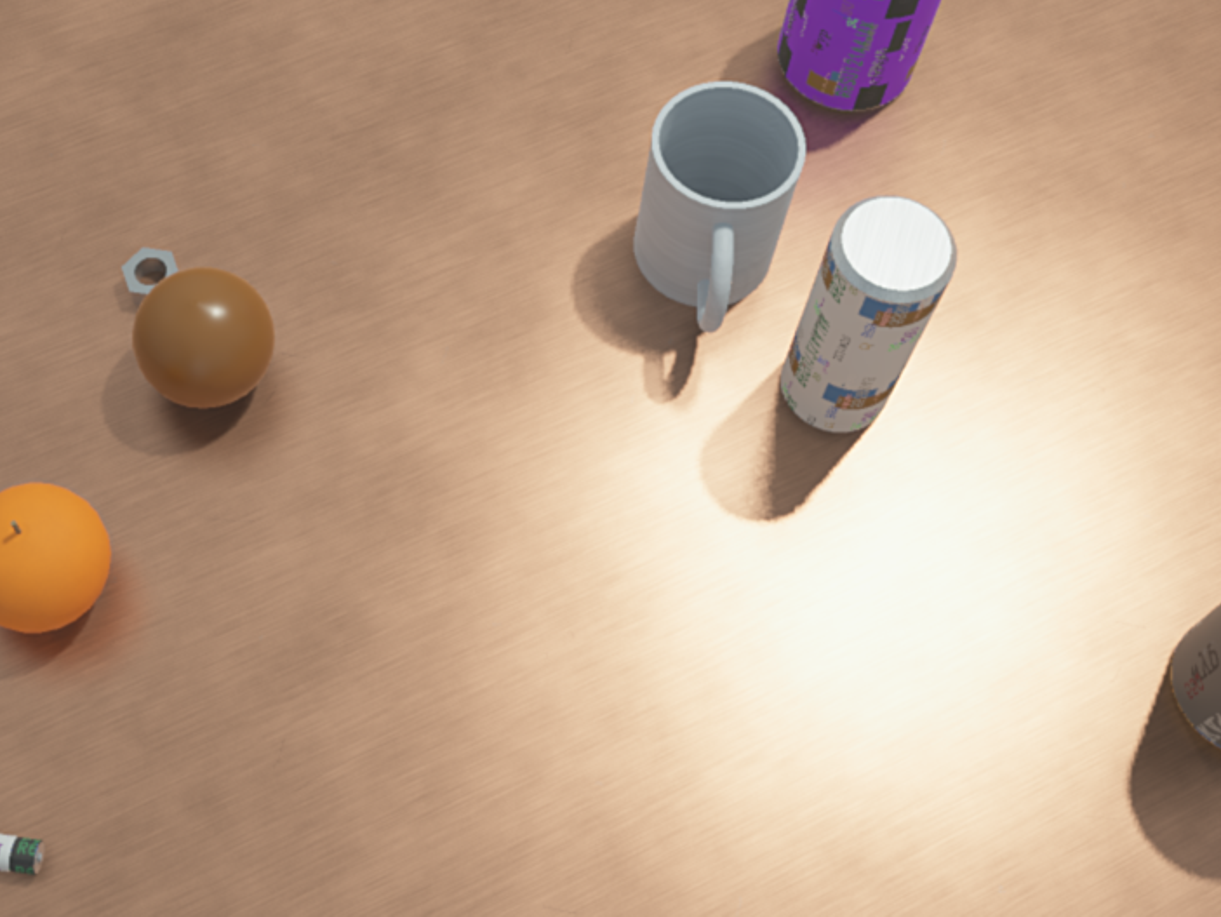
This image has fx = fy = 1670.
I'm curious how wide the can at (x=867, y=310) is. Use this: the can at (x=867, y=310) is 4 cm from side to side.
4 cm

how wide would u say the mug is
5.3 cm

